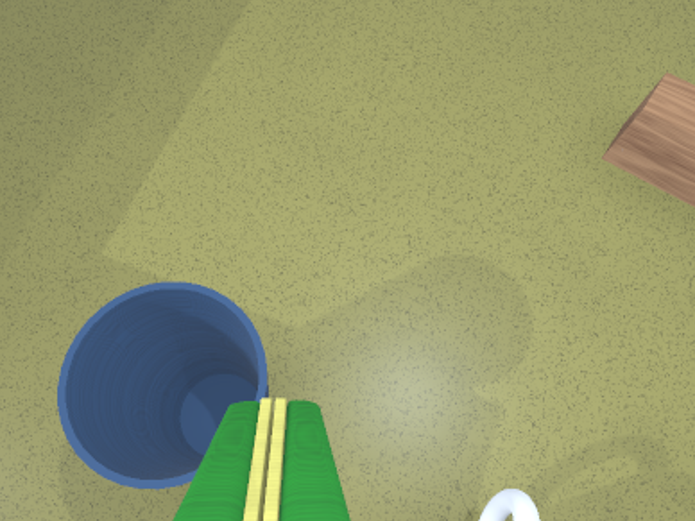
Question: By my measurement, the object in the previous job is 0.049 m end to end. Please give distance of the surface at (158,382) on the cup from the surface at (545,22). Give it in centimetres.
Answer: Around 38.5 cm.

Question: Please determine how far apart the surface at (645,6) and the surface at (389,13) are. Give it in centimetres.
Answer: Roughly 19.8 cm.

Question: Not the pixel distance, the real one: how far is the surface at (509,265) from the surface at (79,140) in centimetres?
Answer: ~30.9 cm

